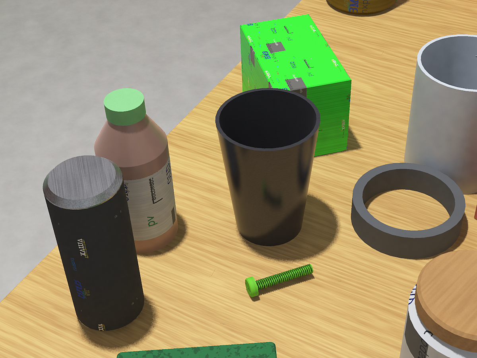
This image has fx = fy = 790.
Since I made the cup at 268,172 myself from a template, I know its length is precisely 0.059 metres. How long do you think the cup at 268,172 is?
0.059 metres
